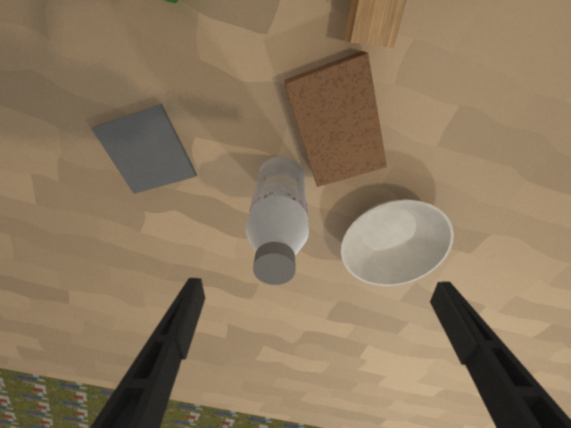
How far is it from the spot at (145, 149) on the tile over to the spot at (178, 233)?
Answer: roughly 11.5 cm
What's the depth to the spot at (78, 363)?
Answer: roughly 54.3 cm
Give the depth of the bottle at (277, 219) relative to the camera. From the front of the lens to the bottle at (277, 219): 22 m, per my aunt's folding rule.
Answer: Roughly 22 cm. The 22 m figure must have the wrong number or unit.
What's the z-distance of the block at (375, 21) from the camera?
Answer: roughly 21.8 cm
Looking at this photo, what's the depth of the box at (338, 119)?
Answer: roughly 26.6 cm
